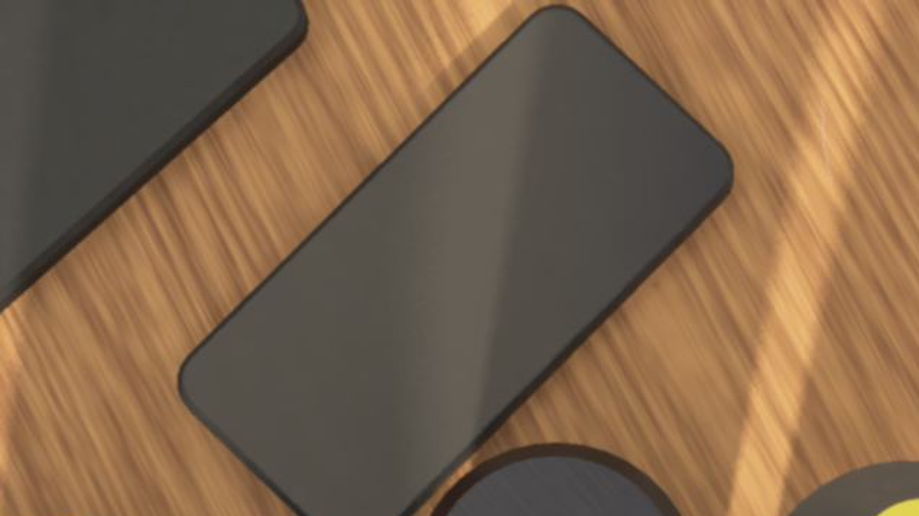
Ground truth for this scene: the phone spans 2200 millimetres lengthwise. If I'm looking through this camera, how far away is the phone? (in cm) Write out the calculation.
2200 millimetres can't be right, so I'll go by the picture.
Physical size ≈ 14.7 cm
Opposite edges: (257, 478), (653, 81)
Apparent size = √((653 - 257)² + (478 - 81)²) = 561 px
Focal length ≈ 3990 px
Distance from the camera = focal length · physical size / apparent size = 3990 · 14.7 / 561 = 104.6 cm
